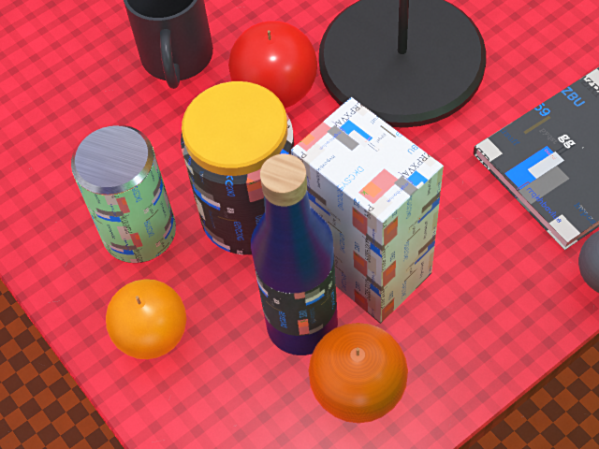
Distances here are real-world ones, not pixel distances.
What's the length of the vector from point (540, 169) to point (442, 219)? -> 3.8 in
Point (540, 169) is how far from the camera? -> 37.4 in
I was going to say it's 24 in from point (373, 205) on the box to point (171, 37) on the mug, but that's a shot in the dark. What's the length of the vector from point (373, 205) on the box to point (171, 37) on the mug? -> 12.7 in
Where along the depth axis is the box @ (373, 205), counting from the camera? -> 29.9 in
